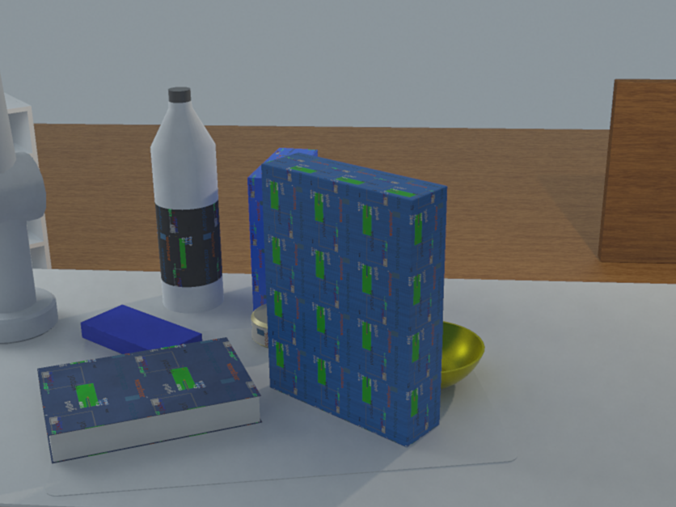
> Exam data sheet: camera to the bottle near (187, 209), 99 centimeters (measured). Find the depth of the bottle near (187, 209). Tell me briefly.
99 centimeters from the camera.
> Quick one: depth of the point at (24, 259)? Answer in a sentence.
The depth is 96.9 centimeters.
